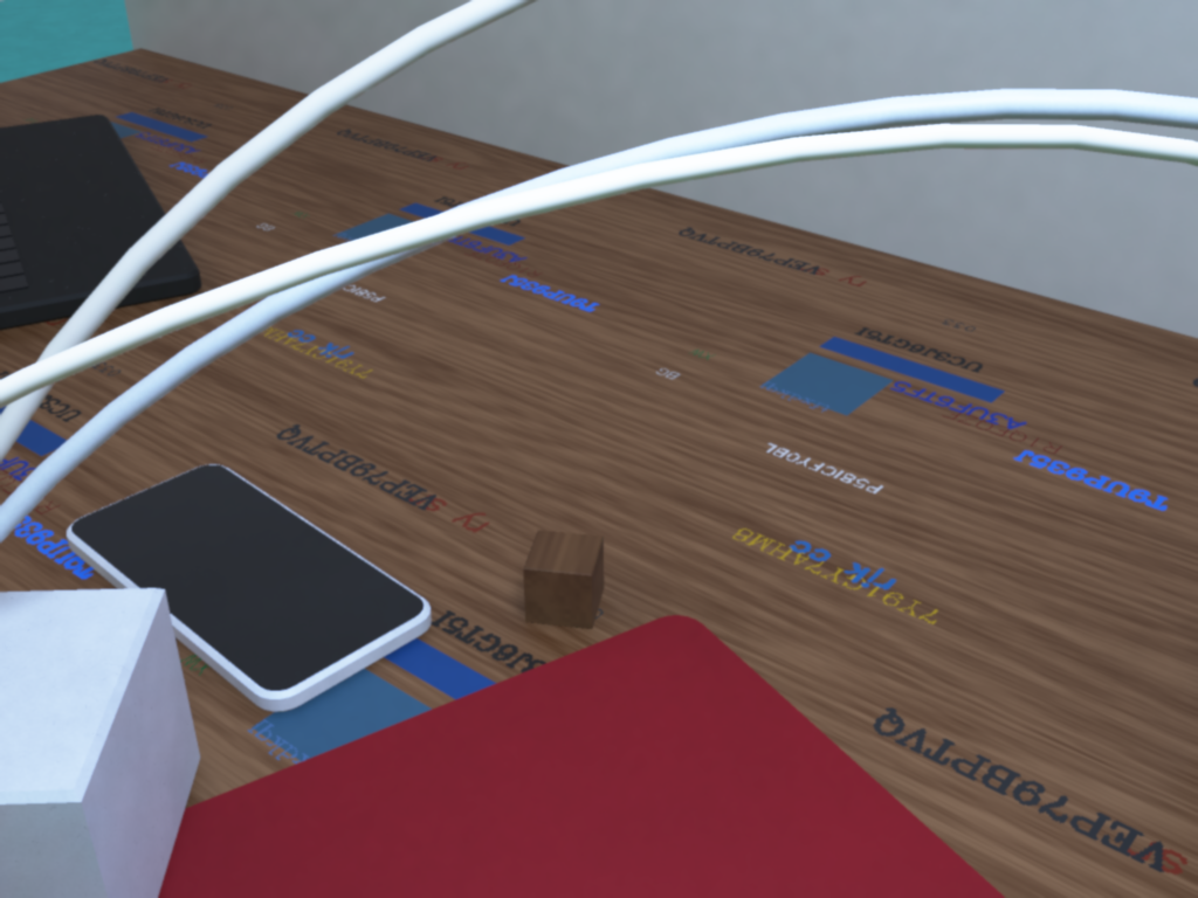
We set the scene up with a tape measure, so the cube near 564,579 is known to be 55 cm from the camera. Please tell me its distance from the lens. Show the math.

Distance from the camera ~ 55.0 cm, as given
Answer: 55.0 cm
